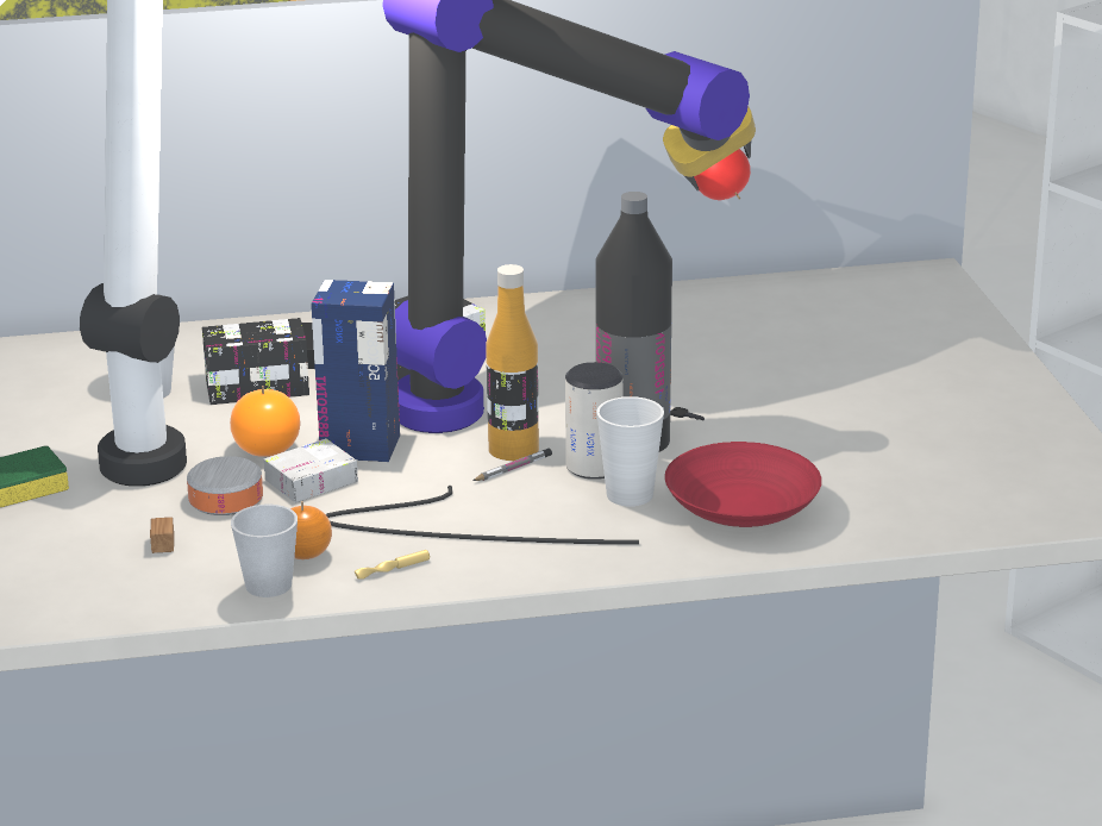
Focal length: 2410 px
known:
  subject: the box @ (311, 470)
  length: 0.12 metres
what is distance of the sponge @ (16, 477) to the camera approximately 3.45 metres
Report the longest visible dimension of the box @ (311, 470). 0.12 metres
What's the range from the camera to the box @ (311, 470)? approximately 3.46 metres
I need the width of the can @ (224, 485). approximately 0.11 metres
